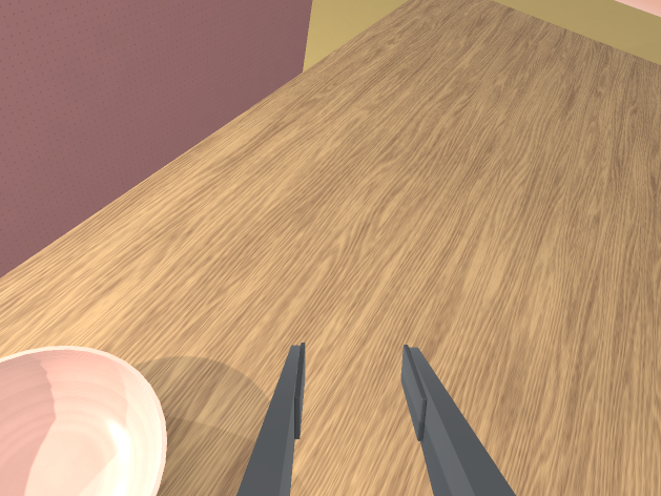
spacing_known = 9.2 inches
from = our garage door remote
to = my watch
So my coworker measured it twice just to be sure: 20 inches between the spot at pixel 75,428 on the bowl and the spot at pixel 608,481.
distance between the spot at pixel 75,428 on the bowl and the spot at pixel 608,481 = 20 inches
